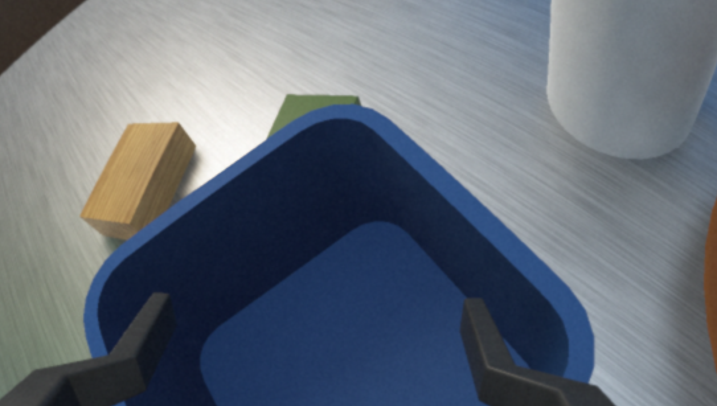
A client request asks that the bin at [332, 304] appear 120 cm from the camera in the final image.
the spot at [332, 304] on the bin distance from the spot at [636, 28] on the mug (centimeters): 16.2
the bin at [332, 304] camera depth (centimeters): 20.1
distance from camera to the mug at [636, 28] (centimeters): 14.7
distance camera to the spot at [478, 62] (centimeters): 26
